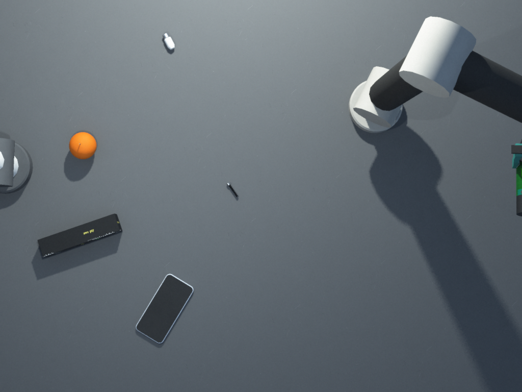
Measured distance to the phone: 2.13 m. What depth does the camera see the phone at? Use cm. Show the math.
Depth = 213.0 cm (as stated)
Answer: 213.0 cm
